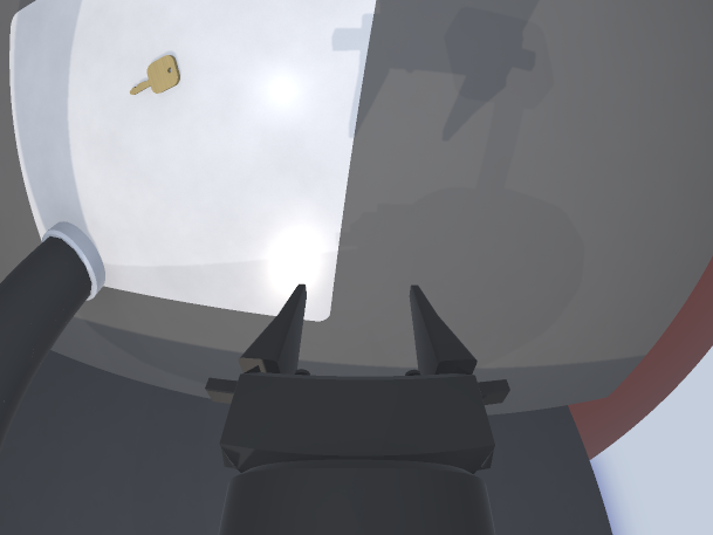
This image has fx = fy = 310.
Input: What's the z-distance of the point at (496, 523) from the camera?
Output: ~34.2cm.
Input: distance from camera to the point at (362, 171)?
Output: ~19.9cm.
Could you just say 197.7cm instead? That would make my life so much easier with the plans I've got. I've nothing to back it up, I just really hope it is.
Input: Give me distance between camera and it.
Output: ~19.9cm.
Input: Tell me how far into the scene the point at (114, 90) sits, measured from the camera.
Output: ~15.2cm.
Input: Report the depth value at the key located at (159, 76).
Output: ~15cm.
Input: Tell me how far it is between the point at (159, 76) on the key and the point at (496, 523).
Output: ~67.9cm.
